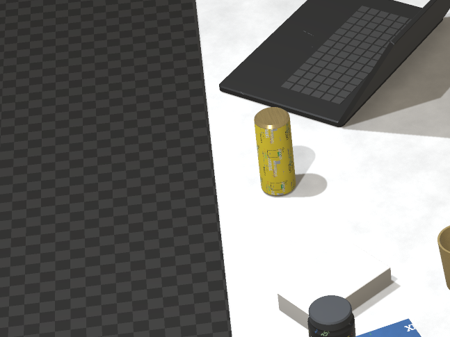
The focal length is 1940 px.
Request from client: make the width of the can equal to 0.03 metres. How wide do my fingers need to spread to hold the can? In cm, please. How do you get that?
Depth ≈ 288.0 cm
Edges: (257, 153), (292, 149)
Span in pixels = √((292 - 257)² + (153 - 149)²) = 35 px
Physical span = depth · span in pixels / focal length = 288.0 · 35 / 1940 = 5.2 cm
